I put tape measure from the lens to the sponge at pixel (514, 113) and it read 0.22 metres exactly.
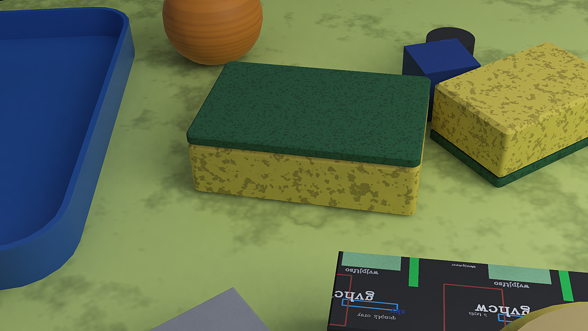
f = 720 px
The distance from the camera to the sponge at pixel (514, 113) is 0.22 metres.
